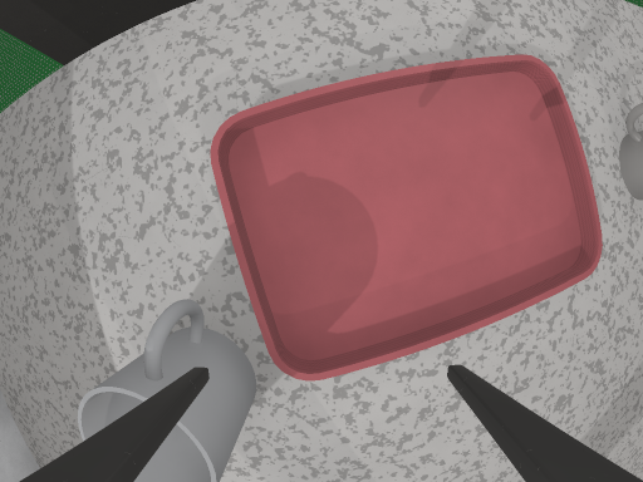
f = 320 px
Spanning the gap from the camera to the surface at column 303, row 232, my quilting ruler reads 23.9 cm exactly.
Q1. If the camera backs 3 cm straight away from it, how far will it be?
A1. 26.9 cm

